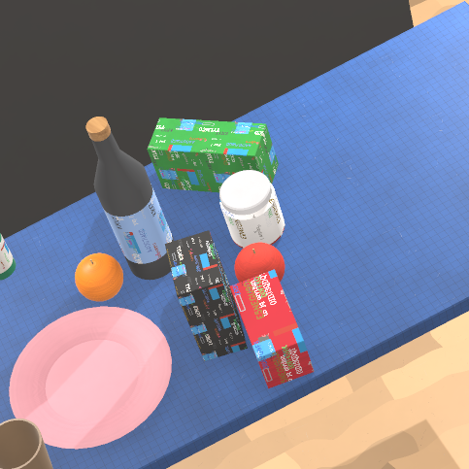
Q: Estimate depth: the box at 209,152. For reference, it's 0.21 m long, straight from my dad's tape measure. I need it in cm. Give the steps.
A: Real span = 21.0 cm (as stated)
Opposite edges: (148, 152), (277, 160)
Span in the image = √((277 - 148)² + (160 - 152)²) = 129 px
Focal length ≈ 1640 px
Depth = focal length · real span / span in the image = 1640 · 21.0 / 129 = 267.0 cm
